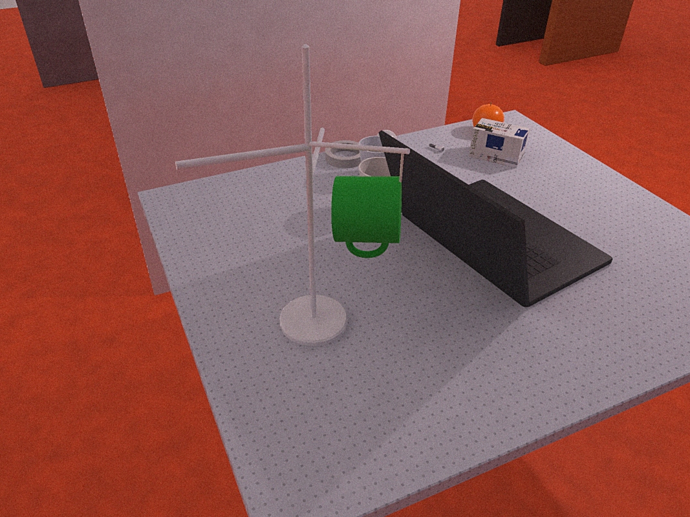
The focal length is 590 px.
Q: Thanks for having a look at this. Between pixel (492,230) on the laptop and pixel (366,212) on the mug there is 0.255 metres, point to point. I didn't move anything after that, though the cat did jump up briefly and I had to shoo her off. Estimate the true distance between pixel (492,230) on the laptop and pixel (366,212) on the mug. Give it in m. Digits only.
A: 0.255
